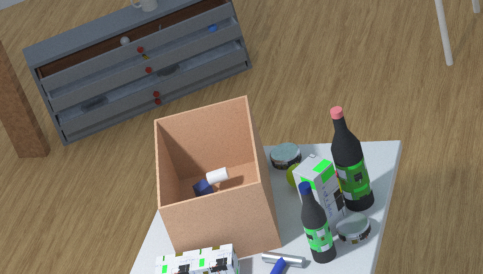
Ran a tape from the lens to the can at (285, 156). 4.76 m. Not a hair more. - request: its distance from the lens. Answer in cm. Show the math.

Distance = 476.0 cm, as given
Answer: 476.0 cm
